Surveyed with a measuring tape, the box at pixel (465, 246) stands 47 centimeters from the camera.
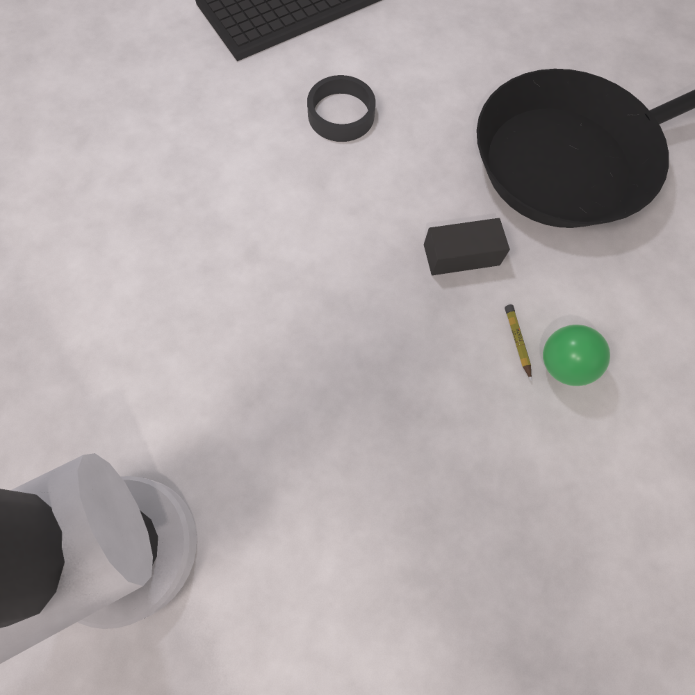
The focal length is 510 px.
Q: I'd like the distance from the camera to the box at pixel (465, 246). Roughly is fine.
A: 47 centimeters.
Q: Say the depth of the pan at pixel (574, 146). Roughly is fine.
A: Approx. 55 centimeters.
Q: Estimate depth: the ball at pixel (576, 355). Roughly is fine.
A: Approx. 42 centimeters.
